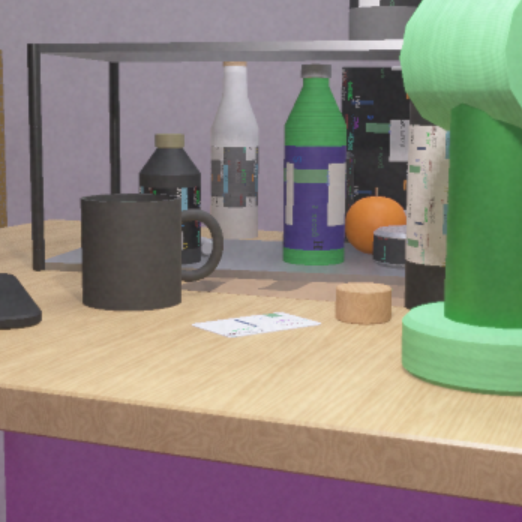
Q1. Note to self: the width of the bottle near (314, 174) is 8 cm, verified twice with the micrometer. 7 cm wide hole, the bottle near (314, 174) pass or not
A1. Nope

